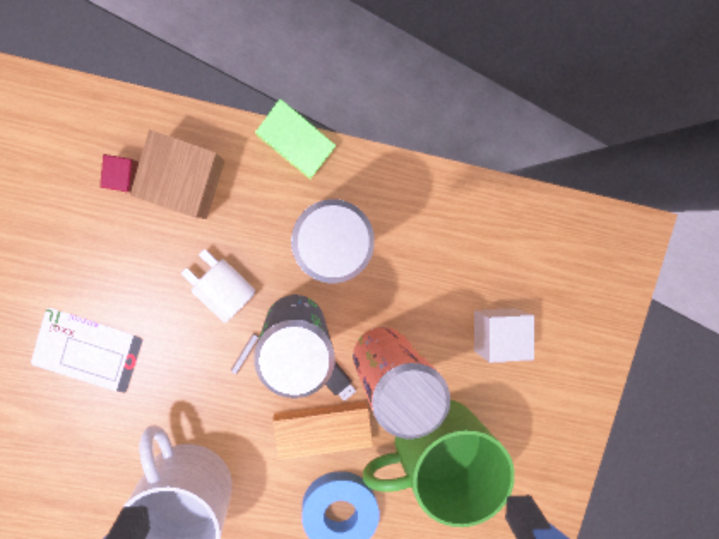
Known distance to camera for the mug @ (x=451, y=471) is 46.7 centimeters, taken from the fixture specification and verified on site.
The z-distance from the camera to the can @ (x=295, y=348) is 31.9 centimeters.
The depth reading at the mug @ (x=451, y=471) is 46.7 centimeters.
